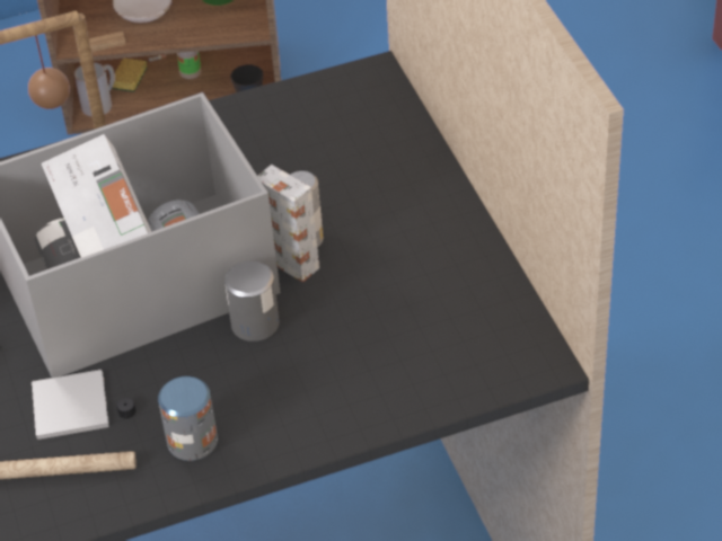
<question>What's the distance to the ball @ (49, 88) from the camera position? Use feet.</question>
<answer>about 9.5 ft</answer>
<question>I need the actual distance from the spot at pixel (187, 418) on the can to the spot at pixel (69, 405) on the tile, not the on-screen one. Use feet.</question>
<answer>about 0.8 ft</answer>
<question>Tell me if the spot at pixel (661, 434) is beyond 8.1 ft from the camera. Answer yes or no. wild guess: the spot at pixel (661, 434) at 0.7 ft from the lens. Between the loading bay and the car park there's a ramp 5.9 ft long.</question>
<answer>yes</answer>
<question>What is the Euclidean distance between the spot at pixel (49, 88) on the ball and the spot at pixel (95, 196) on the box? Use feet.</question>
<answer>about 0.9 ft</answer>
